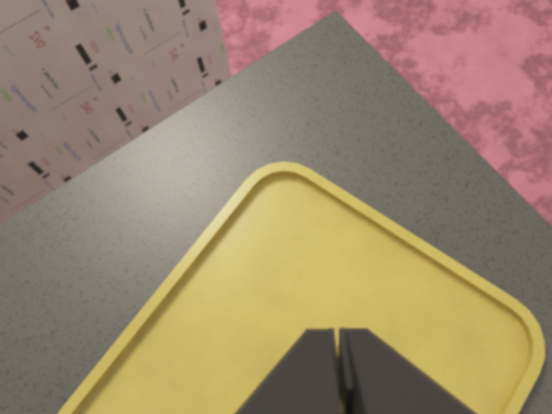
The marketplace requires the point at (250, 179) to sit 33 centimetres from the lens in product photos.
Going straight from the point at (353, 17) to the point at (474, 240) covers 123.9 centimetres.
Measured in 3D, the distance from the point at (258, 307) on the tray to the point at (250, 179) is 9.6 centimetres.
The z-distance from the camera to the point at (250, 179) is 40.1 centimetres.
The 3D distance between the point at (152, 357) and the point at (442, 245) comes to 22.3 centimetres.
